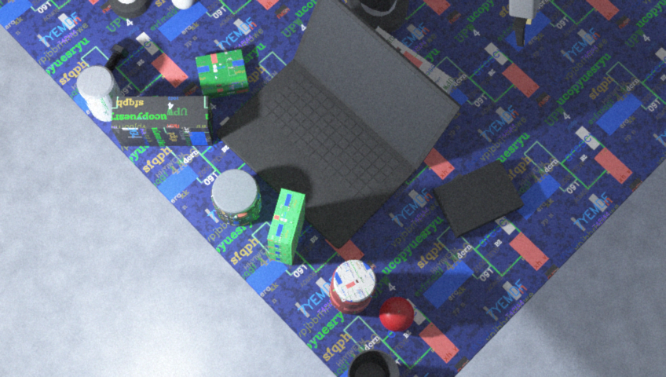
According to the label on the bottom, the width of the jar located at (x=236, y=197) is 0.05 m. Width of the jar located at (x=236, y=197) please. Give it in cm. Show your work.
Physical size ≈ 5.0 cm (as stated)
There's nothing to calculate: the width is 5.0 cm.
